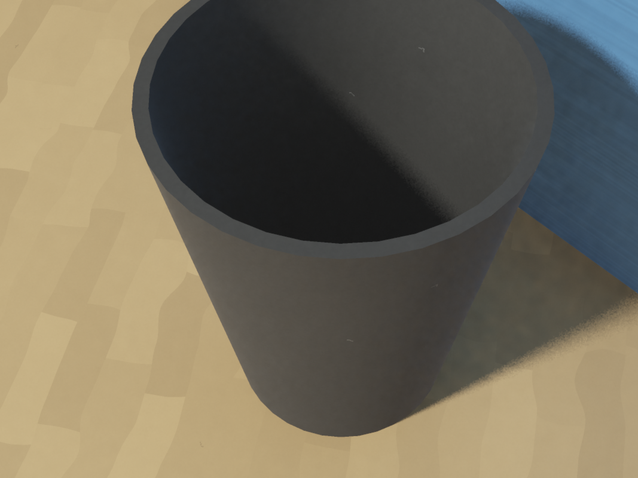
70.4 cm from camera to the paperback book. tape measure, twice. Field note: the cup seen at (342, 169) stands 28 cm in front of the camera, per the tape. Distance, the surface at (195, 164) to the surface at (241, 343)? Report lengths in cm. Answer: 4.8 cm
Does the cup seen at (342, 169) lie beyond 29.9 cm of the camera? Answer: No
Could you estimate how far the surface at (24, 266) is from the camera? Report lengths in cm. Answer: 31.7 cm
